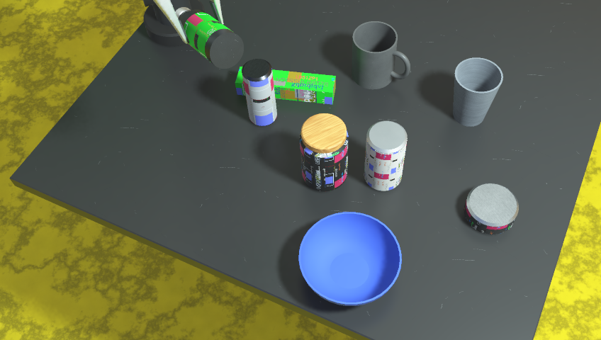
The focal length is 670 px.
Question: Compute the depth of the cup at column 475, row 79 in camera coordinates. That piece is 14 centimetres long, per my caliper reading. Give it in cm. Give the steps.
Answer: Real size = 14.0 cm (from the question)
Edge pixels: (456, 121), (486, 59)
Apparent size = sqrt((486 - 456)**2 + (121 - 59)**2) = 69 px
Depth = focal length * real size / apparent size = 670 * 14.0 / 69 = 135.9 cm
